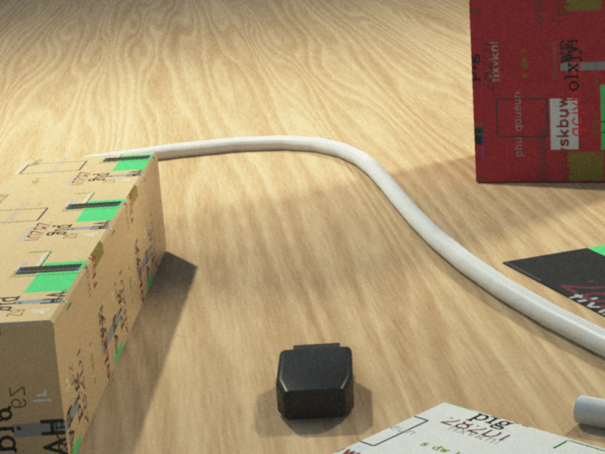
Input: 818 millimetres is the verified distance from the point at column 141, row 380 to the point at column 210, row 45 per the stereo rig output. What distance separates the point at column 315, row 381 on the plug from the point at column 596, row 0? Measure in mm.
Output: Straight line: 292 millimetres.
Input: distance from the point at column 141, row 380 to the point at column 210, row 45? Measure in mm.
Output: It comes to 818 millimetres.
